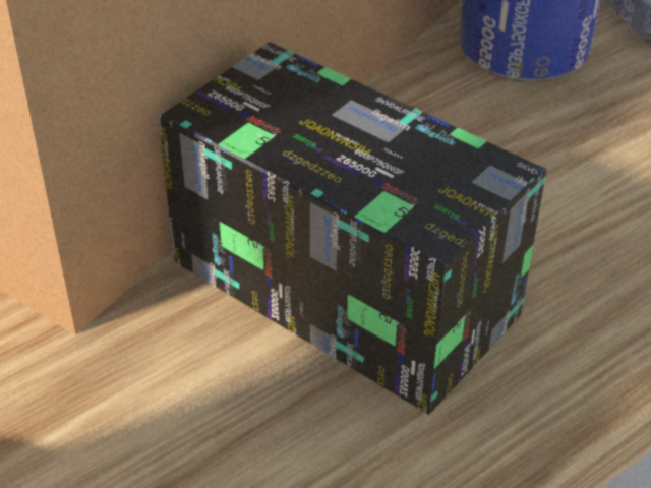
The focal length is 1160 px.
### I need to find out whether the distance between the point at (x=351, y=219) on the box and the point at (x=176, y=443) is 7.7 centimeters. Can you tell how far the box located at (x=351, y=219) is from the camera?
Approximately 38.7 centimeters

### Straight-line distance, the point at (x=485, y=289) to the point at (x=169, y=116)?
Approximately 13 centimeters

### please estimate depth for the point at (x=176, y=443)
Approximately 41.2 centimeters

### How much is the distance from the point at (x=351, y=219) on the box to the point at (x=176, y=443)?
Approximately 10.3 centimeters

